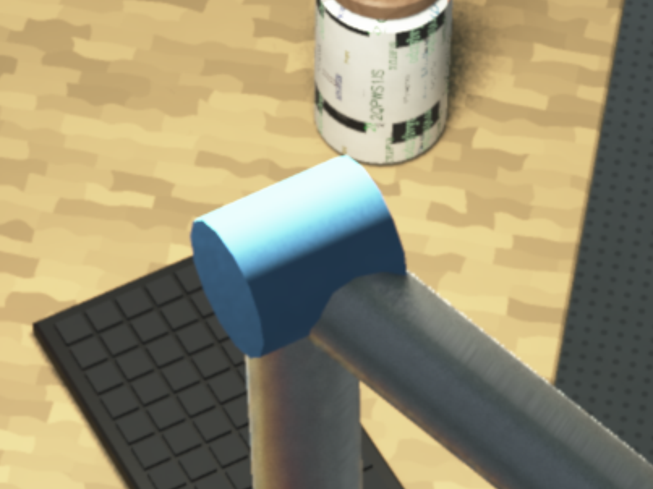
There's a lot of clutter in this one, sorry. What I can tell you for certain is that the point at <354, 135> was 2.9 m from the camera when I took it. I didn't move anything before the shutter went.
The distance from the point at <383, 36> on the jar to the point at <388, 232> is 0.76 m.
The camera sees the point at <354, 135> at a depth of 2.9 m.
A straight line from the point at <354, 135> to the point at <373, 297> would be 0.85 m long.
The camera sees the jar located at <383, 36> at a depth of 2.8 m.
